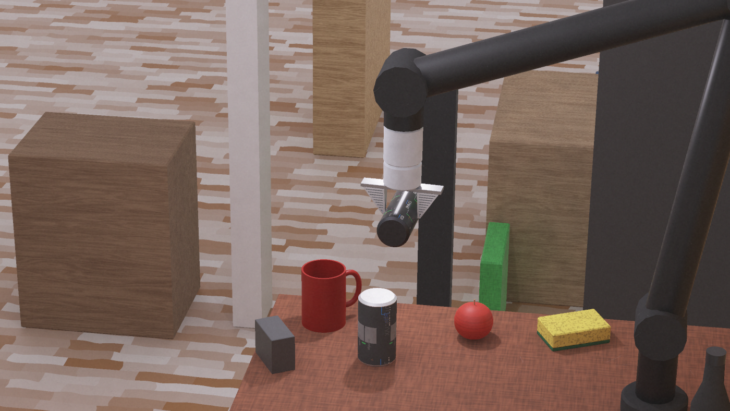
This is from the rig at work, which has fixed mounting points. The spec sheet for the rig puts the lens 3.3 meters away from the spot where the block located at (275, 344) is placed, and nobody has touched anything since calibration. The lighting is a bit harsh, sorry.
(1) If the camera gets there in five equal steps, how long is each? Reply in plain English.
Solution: It works out to 0.66 meters.
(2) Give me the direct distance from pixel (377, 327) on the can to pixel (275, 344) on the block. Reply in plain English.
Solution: Straight line: 0.19 meters.
